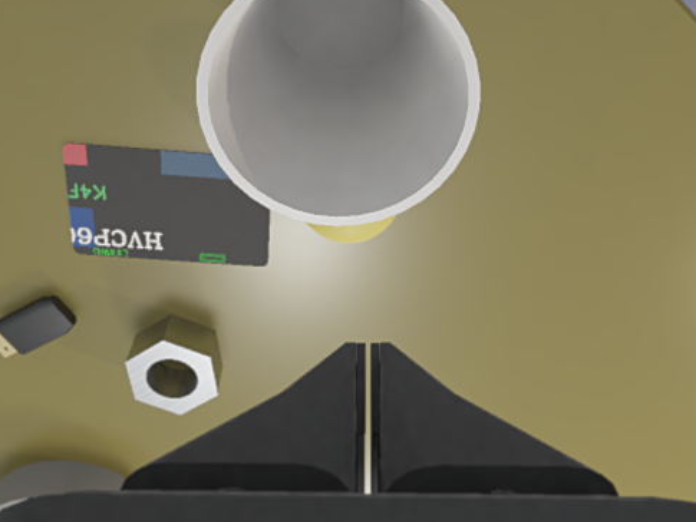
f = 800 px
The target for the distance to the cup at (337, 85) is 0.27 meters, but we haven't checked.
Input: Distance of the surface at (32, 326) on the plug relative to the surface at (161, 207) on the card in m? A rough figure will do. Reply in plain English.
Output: Measured point to point, the surface at (161, 207) on the card and the surface at (32, 326) on the plug are 0.09 meters apart.
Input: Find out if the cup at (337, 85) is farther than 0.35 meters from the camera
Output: no
